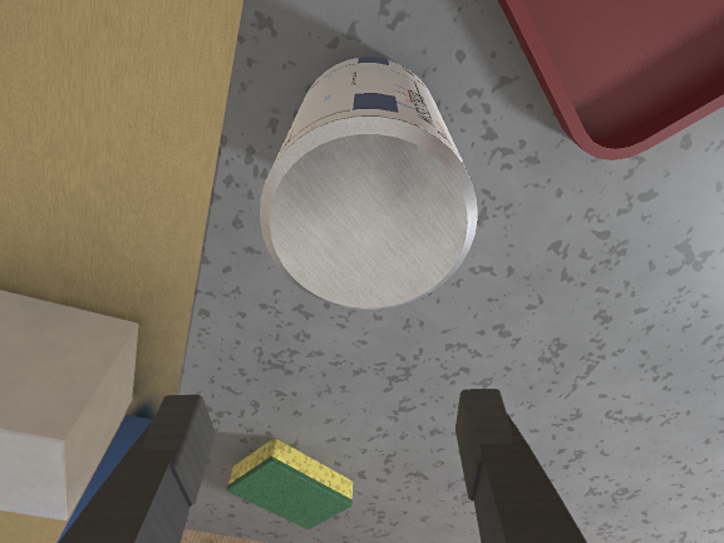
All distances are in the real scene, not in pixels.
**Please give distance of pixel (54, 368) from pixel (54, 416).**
about 12.5 centimeters

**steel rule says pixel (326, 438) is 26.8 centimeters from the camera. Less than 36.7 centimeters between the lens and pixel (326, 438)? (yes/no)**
yes

